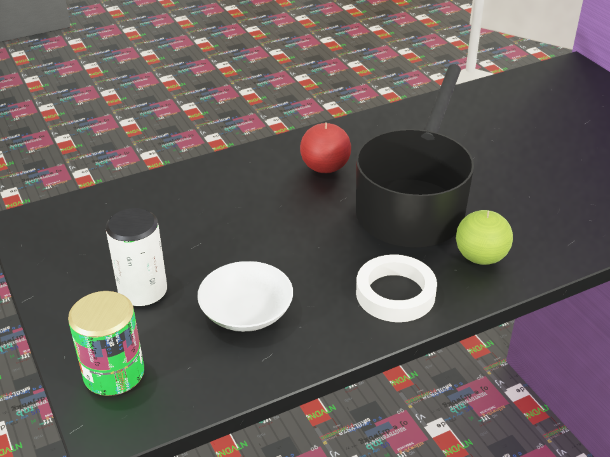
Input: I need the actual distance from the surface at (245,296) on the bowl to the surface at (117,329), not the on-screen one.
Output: ~23.2cm
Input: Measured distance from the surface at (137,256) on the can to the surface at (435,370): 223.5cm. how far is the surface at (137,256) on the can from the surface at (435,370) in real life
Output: 223.5cm
